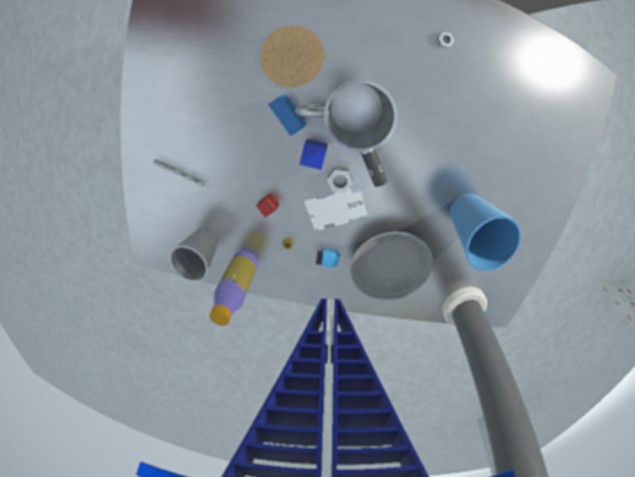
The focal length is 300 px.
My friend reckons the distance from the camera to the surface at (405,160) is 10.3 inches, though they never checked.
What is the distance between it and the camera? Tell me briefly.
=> About 15.9 inches from the camera.
